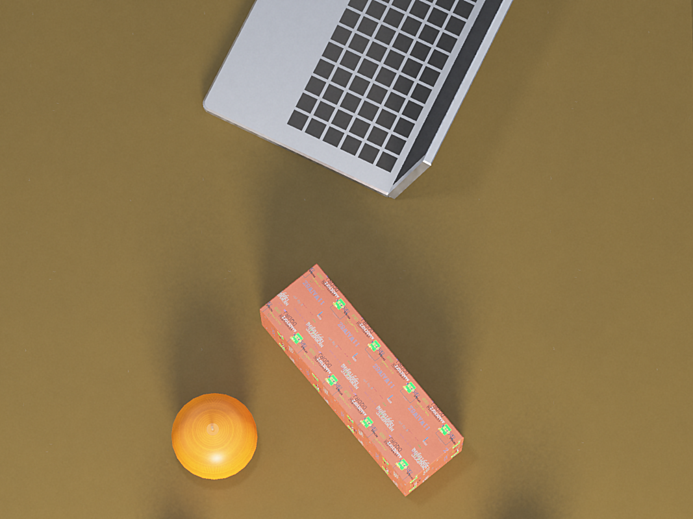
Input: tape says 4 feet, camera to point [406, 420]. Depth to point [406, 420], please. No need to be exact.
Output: 4 feet
